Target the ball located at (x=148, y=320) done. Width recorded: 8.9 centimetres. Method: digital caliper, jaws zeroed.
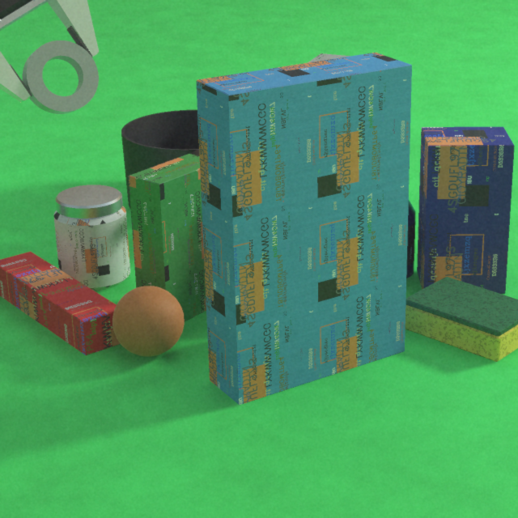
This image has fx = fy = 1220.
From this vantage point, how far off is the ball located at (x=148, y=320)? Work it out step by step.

Physical size = 8.9 cm (from the question)
Edges: (123, 296), (172, 345)
Size in the image = sqrt((172 - 123)^2 + (345 - 296)^2) = 69 px
Distance = focal length * physical size / size in the image = 1220 * 8.9 / 69 = 157.4 cm
